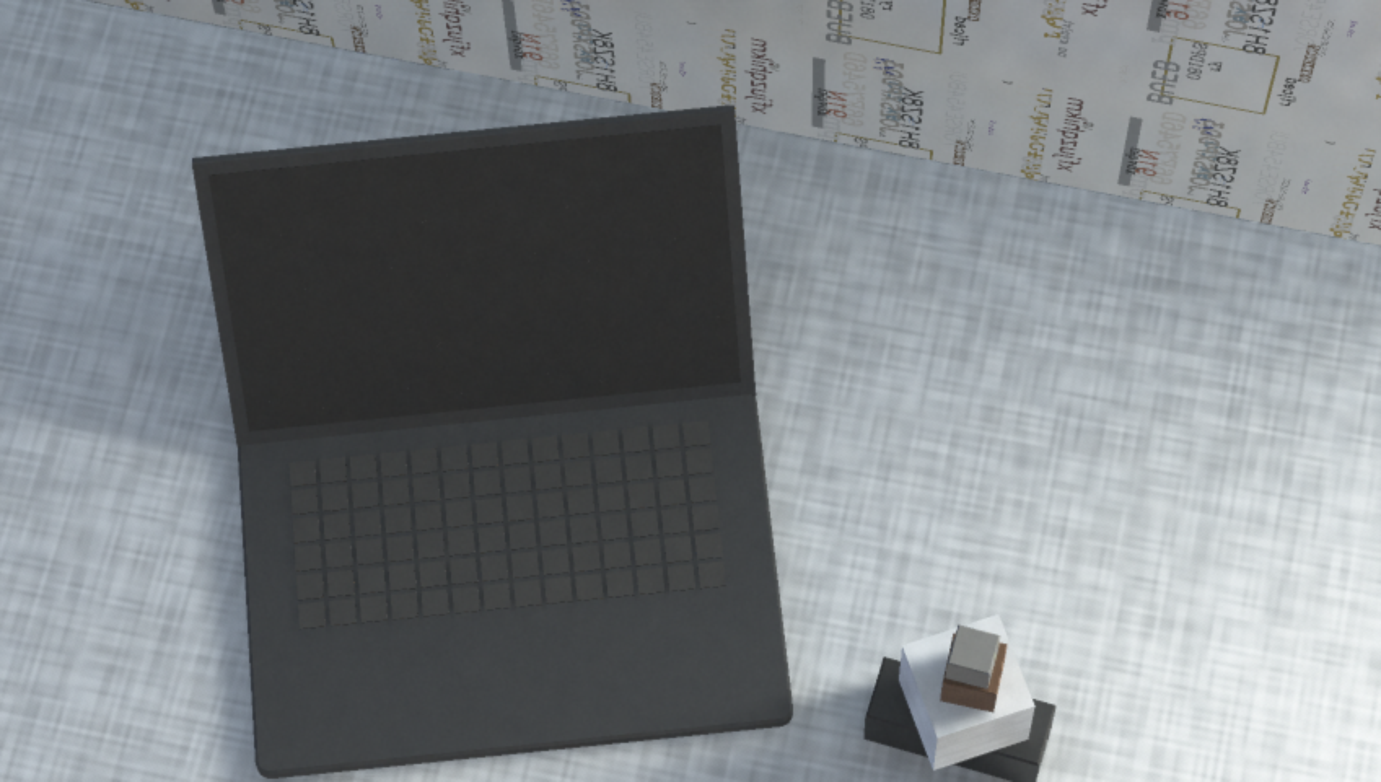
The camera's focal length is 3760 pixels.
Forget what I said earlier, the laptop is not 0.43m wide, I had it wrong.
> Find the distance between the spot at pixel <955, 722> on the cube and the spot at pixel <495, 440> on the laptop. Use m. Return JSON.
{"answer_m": 0.36}
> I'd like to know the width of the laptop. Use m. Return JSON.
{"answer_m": 0.33}
